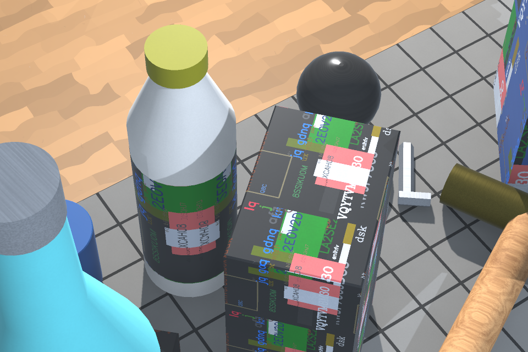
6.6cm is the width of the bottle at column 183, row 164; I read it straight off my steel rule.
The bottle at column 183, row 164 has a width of 6.6cm.
